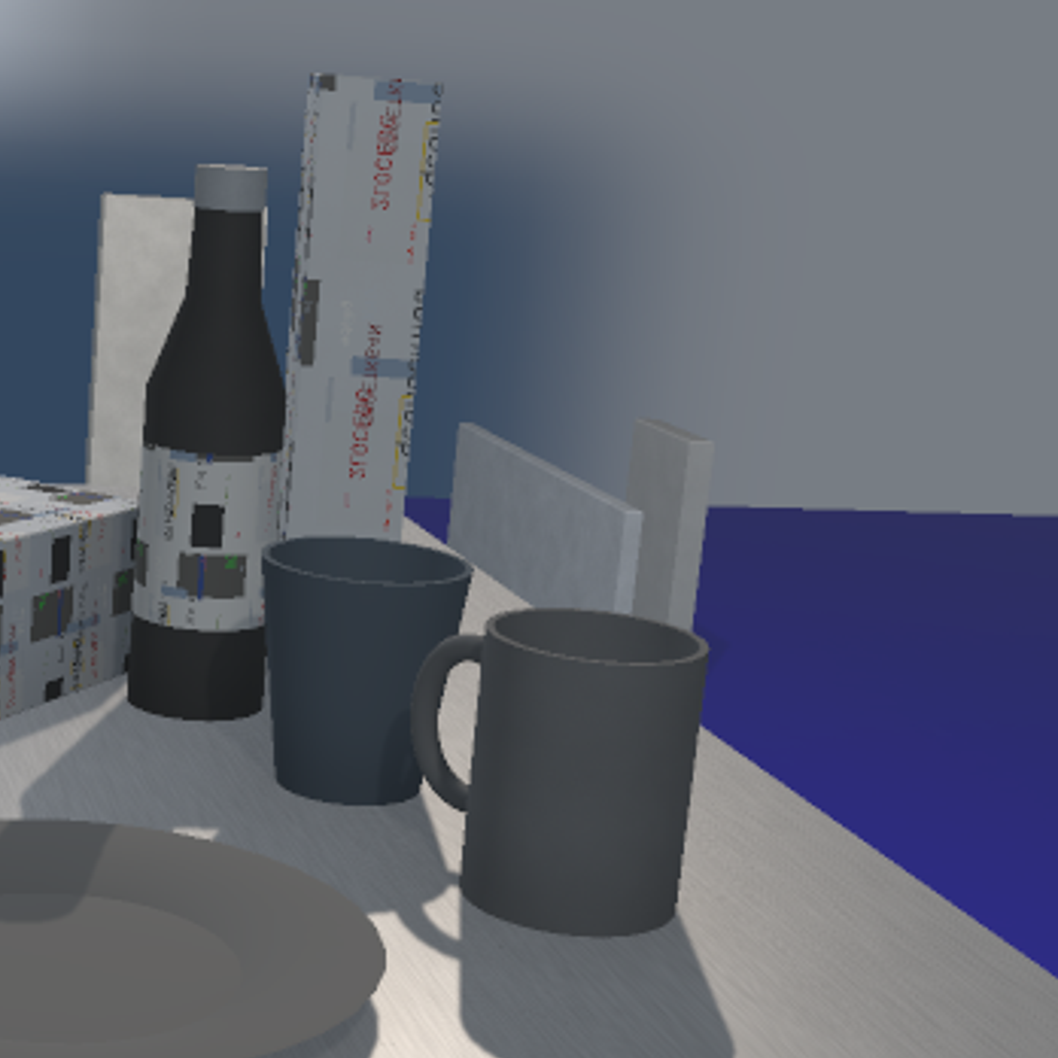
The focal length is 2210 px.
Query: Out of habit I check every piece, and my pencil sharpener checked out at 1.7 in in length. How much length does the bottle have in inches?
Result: around 9.1 in
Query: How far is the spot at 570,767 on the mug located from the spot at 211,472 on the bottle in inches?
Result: around 10 in
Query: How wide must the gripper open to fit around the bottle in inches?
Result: around 2.3 in
